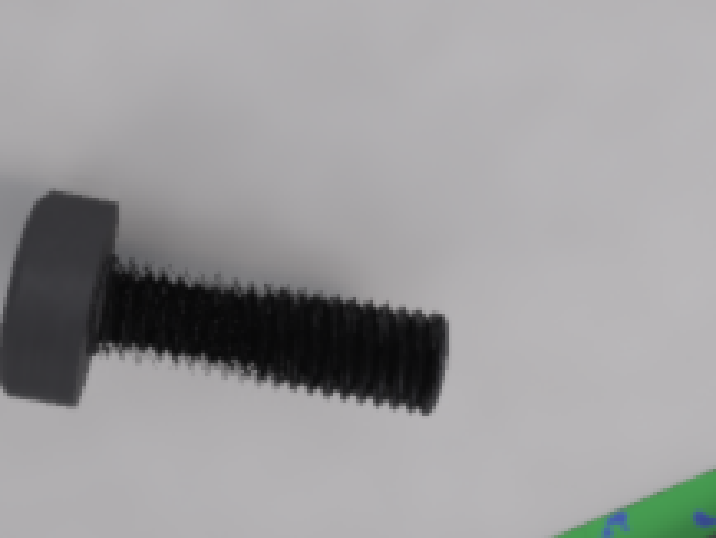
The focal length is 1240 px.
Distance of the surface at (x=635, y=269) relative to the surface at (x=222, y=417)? 2.9 inches
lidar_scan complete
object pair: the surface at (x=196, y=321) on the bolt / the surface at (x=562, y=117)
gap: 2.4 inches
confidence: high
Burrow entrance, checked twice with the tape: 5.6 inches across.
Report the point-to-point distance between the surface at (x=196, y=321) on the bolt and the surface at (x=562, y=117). 2.4 inches
